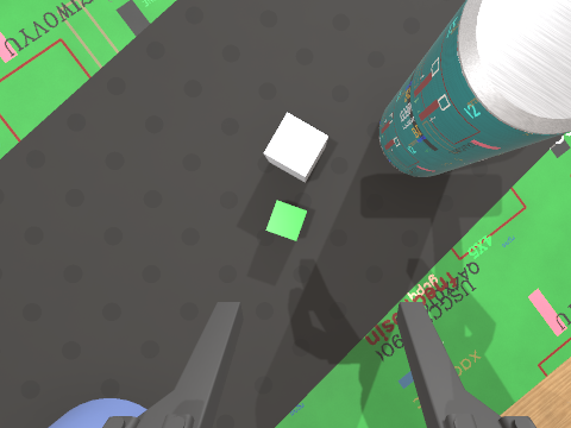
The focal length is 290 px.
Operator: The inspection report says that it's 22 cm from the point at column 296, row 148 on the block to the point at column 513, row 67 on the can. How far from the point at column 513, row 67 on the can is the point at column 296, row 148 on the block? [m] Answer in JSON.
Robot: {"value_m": 0.22}
